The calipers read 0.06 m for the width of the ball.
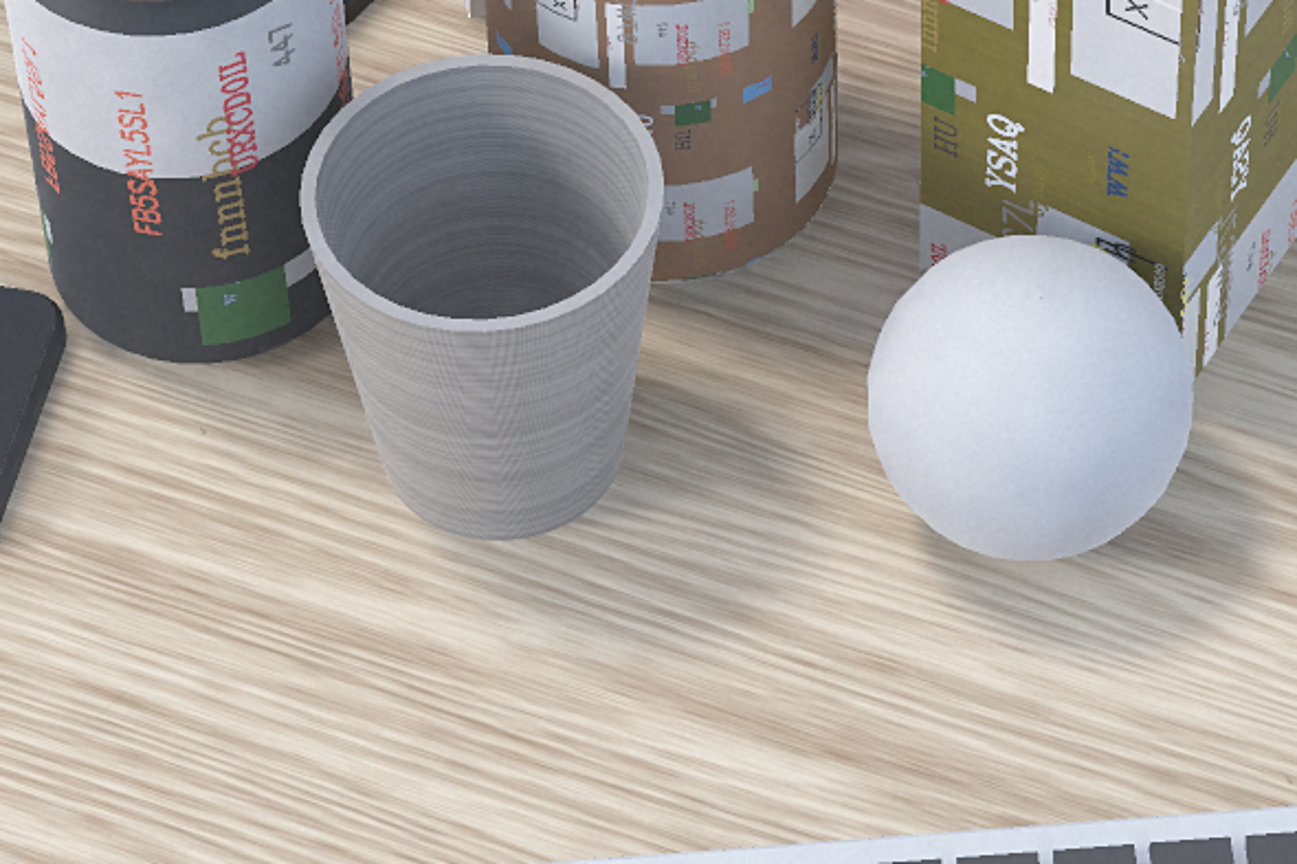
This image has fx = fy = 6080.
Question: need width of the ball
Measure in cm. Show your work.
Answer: Real span = 6.0 cm (from the question)
Answer: 6.0 cm
